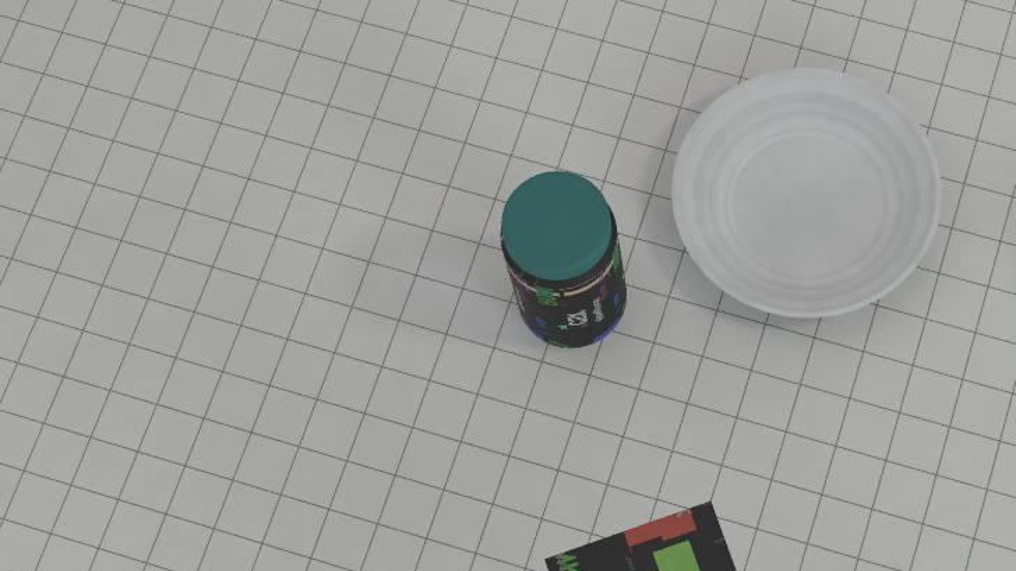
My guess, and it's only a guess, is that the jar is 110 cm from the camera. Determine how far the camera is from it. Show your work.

Actual span ≈ 5.8 cm
Opposite edges: (509, 273), (619, 245)
Apparent span = √((619 - 509)² + (273 - 245)²) = 114 px
Focal length ≈ 2390 px
Depth = focal length · actual span / apparent span = 2390 · 5.8 / 114 = 121.6 cm
